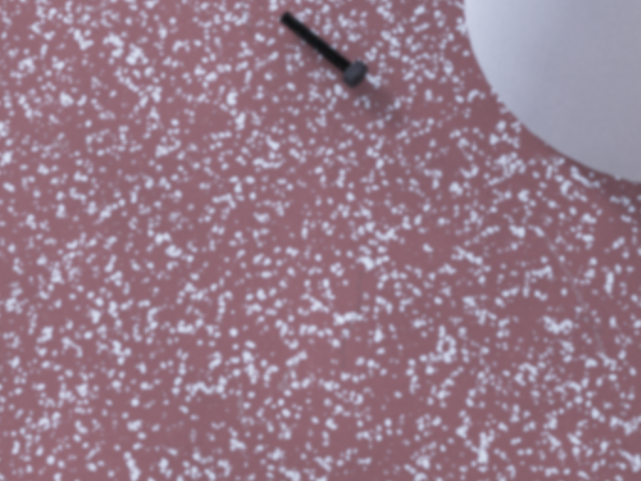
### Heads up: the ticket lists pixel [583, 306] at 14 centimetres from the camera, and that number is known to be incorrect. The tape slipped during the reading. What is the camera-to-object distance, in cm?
18.9 centimetres, roughly.

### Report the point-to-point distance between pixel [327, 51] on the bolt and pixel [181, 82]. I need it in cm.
About 3.1 centimetres, straight-line.

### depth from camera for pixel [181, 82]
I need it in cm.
It's about 20.5 centimetres away.

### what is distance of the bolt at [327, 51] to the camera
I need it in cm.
Close to 20.2 centimetres.

